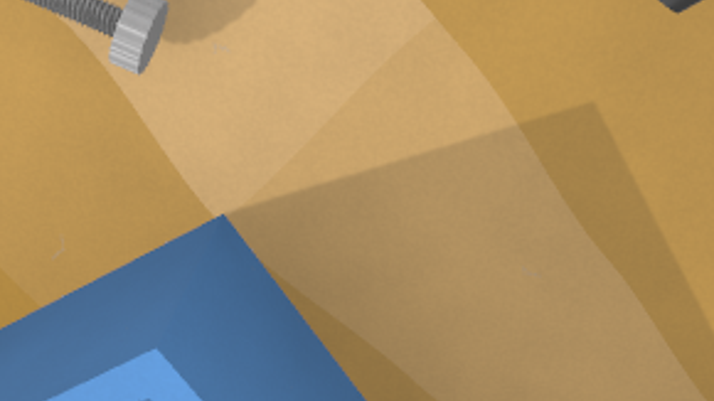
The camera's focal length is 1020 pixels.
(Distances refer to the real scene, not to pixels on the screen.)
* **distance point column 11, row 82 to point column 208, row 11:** 1.4 inches
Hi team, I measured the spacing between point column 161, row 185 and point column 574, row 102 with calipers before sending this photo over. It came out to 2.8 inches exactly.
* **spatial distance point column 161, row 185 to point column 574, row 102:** 2.8 inches
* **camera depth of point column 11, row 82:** 6.8 inches
